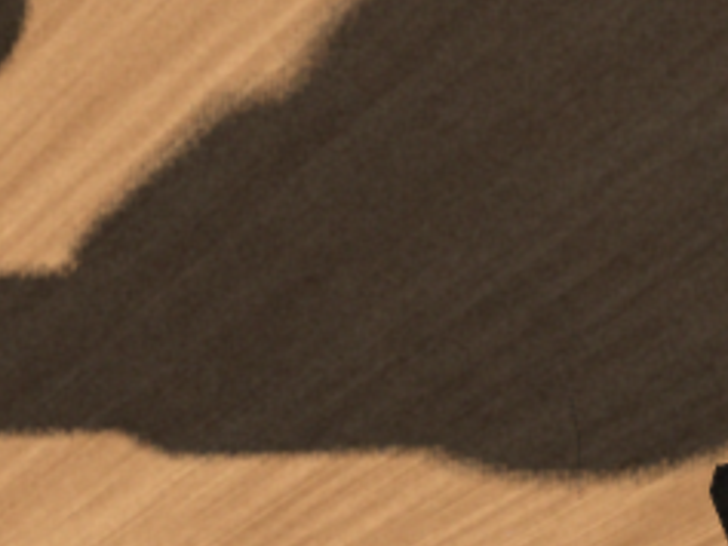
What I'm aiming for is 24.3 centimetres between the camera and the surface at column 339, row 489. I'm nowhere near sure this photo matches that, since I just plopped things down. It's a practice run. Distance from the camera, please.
12.1 centimetres
